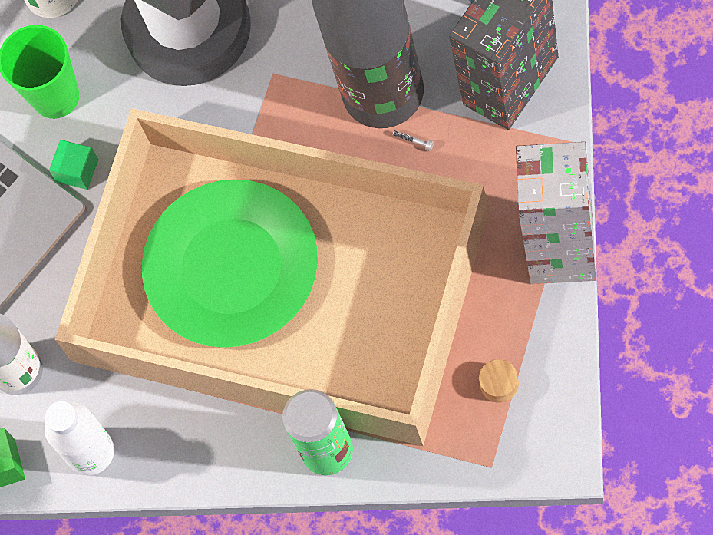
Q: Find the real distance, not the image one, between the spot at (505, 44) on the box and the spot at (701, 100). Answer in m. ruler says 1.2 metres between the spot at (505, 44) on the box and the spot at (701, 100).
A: 1.2
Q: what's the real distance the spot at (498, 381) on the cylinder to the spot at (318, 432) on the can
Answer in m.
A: 0.22
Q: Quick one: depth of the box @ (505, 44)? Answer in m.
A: 2.48
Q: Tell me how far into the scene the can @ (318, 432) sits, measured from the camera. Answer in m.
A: 2.42
